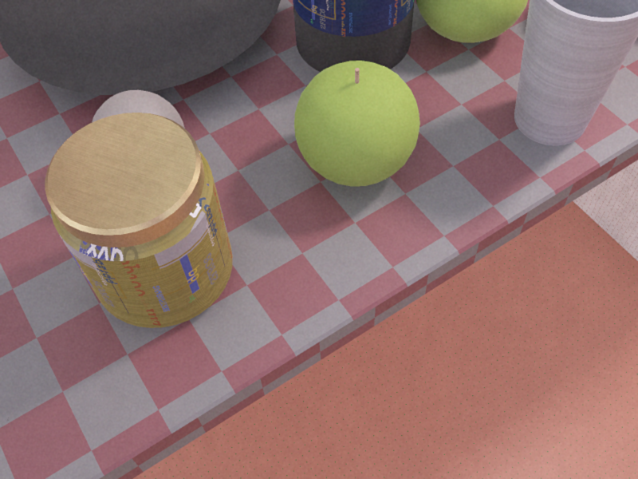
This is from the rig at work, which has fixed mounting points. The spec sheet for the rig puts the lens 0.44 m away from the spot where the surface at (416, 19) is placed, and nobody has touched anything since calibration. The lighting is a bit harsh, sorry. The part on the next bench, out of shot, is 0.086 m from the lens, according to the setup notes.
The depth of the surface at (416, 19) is 0.44 m.
